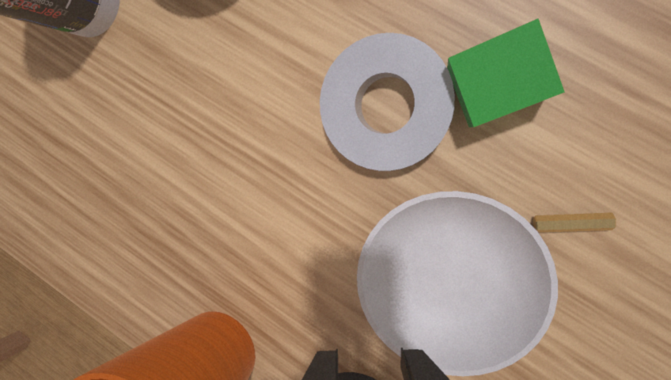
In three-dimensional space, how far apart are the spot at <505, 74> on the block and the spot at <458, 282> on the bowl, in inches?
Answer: 4.6 inches
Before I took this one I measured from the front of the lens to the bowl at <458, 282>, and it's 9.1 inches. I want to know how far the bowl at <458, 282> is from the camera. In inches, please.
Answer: 9.1 inches
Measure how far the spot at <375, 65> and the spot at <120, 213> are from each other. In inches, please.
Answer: 8.2 inches
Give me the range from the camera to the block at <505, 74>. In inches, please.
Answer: 7.1 inches
